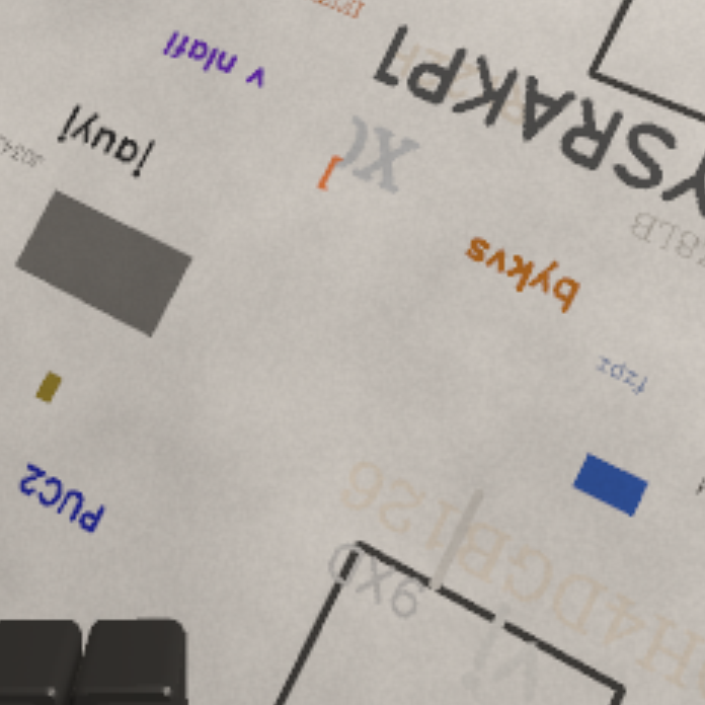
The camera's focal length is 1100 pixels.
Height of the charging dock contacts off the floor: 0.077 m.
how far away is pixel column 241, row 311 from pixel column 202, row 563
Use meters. 0.038 m
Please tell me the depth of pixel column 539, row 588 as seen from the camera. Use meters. 0.159 m
